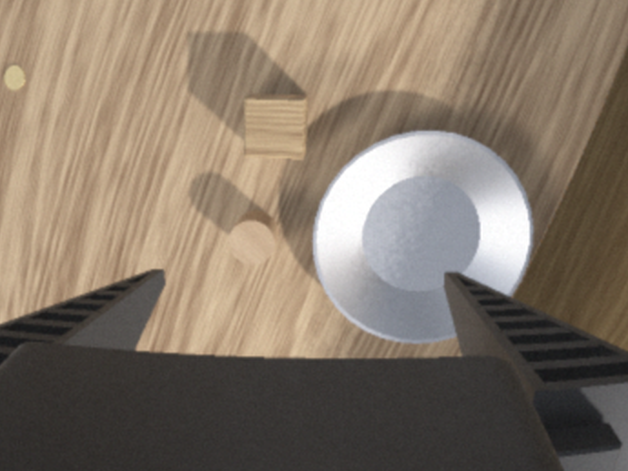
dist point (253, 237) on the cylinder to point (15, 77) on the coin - 222mm
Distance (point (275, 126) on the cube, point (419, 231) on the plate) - 131mm
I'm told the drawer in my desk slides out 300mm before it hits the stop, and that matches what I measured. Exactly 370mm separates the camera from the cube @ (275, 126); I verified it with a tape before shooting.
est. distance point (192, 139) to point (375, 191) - 144mm
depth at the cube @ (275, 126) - 370mm
